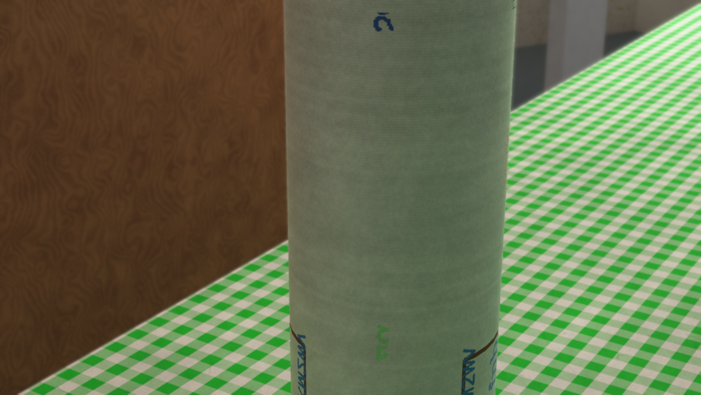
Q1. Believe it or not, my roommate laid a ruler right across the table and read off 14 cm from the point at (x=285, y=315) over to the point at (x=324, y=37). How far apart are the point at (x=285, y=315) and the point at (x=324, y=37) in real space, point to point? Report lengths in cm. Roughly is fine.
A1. 14 cm.

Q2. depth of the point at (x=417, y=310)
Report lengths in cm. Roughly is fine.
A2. 25 cm.

